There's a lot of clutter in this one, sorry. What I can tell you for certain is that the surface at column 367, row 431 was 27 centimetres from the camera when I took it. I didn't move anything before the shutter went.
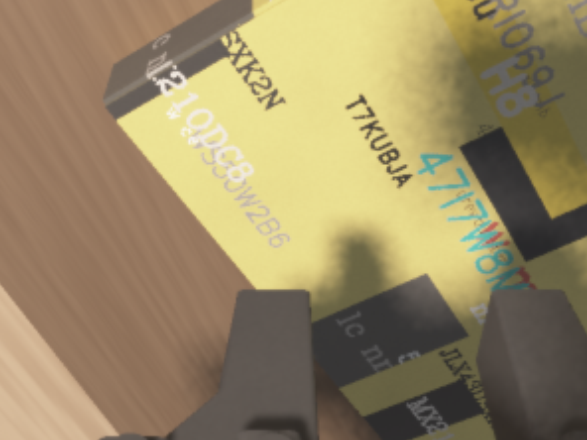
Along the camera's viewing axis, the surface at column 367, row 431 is 27 centimetres out.
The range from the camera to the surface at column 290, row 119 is 18.5 centimetres.
